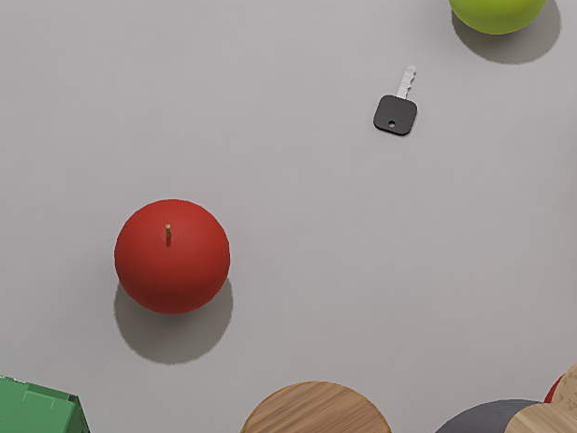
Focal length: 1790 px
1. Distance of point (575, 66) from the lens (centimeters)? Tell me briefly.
Along the camera's viewing axis, point (575, 66) is 102.9 centimeters out.
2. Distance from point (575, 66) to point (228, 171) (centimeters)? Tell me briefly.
Going straight from point (228, 171) to point (575, 66) covers 21 centimeters.
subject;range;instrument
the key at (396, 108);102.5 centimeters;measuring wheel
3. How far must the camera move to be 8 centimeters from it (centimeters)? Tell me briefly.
That would be 94.5 centimeters.
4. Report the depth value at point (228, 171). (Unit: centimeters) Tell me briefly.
Relative to the camera, point (228, 171) sits at a depth of 101.2 centimeters.
